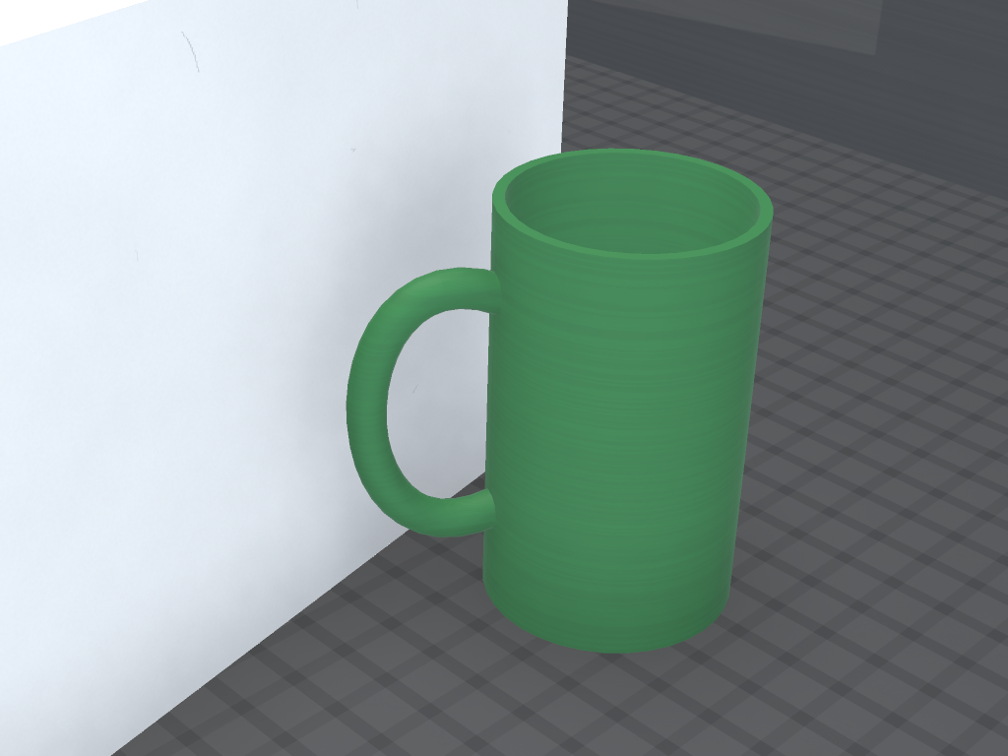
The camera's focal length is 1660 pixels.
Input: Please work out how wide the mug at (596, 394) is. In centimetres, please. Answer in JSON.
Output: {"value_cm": 9.8}
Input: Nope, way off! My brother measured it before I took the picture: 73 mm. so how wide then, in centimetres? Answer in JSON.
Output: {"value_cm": 7.3}
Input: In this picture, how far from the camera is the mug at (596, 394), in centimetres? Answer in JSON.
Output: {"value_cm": 28.7}
